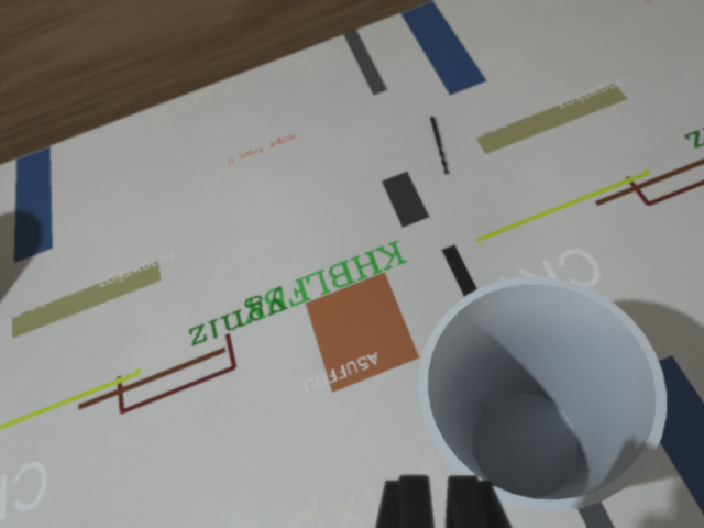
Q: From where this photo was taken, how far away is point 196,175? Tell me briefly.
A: About 39.2 cm.
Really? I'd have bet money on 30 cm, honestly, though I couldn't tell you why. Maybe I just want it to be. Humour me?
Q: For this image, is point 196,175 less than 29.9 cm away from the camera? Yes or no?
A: no
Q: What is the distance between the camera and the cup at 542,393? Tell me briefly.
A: 26 cm, roughly.
